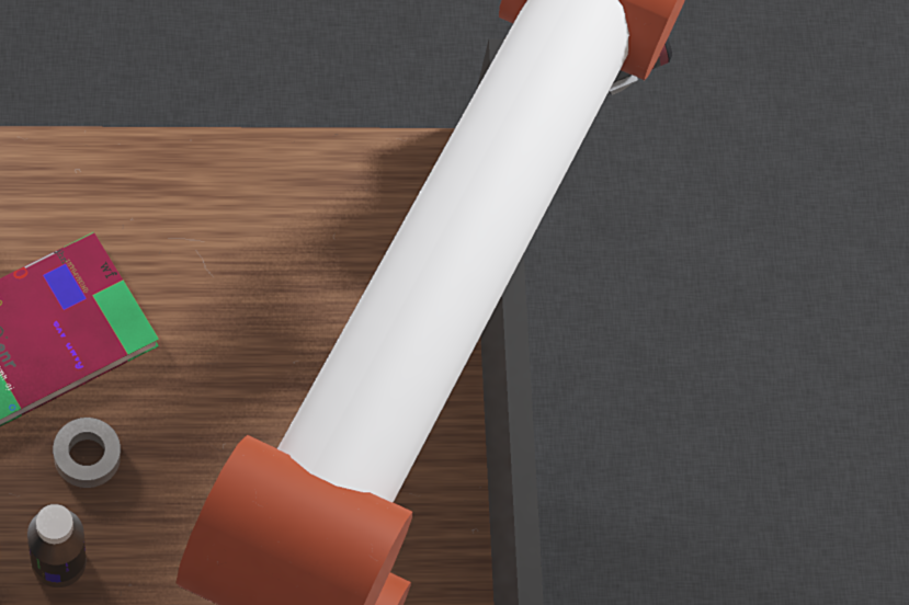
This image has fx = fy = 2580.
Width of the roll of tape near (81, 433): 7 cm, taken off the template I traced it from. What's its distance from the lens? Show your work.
Actual span = 7.0 cm (your figure)
Opposite edges: (54, 452), (120, 452)
Span in pixels = 120 − 54 = 66 px
Distance = focal length × actual span / span in pixels = 2580 × 7.0 / 66 = 273.6 cm
